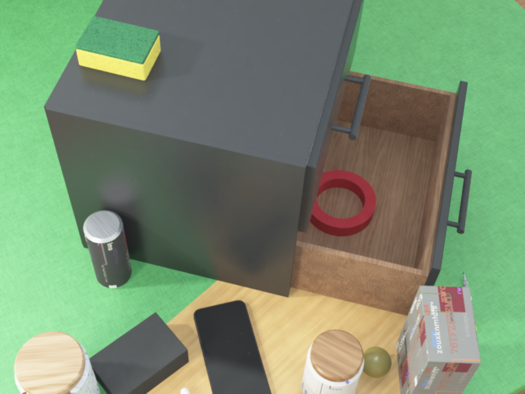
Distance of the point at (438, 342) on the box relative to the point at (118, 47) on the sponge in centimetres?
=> 52.5 centimetres.
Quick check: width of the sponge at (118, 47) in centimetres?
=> 6.5 centimetres.
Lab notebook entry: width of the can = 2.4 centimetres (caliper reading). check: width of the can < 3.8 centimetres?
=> Yep.
